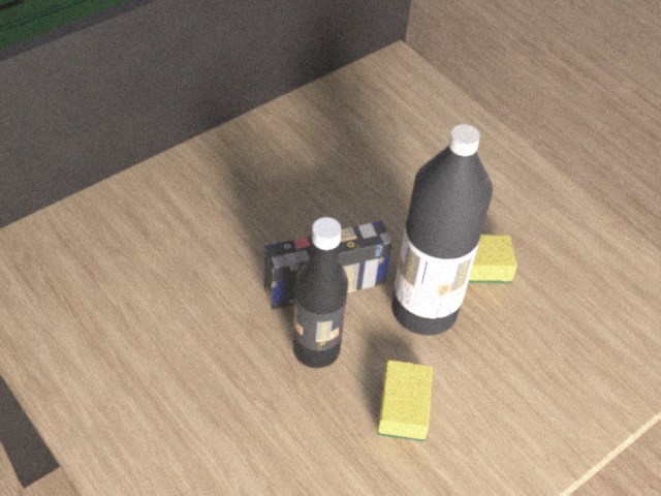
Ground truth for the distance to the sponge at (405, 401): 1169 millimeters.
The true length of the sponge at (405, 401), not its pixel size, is 97 millimeters.
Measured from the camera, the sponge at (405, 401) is 1169 millimeters away.
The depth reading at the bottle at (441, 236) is 1116 millimeters.
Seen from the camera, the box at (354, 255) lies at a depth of 1253 millimeters.
